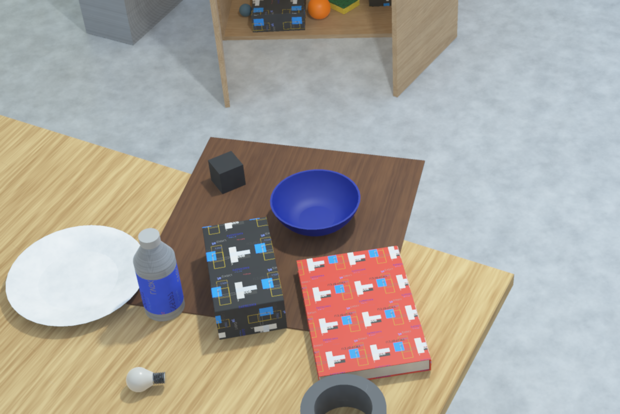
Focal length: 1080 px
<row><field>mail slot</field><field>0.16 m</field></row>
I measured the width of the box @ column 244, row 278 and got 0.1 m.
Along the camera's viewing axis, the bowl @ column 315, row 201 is 1.78 m out.
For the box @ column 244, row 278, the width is 0.1 m.
